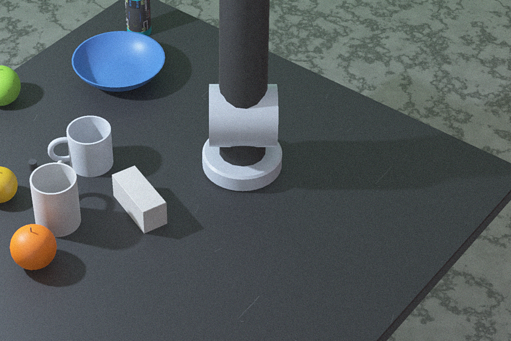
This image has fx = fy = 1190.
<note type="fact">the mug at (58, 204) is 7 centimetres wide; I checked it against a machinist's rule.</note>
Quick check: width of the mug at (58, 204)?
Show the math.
Physical size ≈ 7.0 cm (given)
Answer: 7.0 cm
